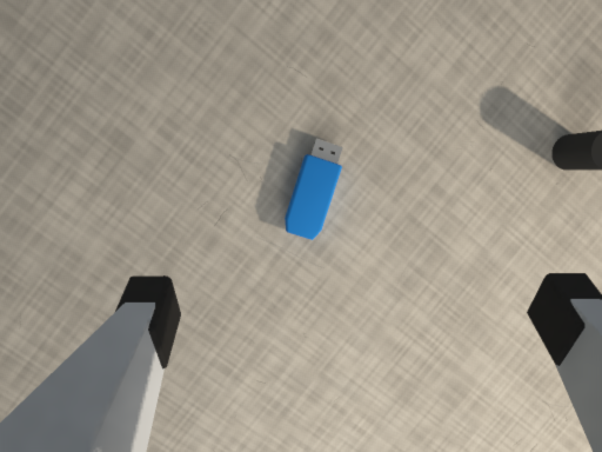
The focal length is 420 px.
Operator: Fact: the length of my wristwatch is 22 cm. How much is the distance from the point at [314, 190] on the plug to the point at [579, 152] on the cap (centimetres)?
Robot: approximately 13.2 cm
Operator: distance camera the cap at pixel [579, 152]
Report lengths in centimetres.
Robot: approximately 20.6 cm
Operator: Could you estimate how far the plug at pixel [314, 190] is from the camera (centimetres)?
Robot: approximately 20.7 cm
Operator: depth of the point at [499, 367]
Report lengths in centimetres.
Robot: approximately 23.9 cm
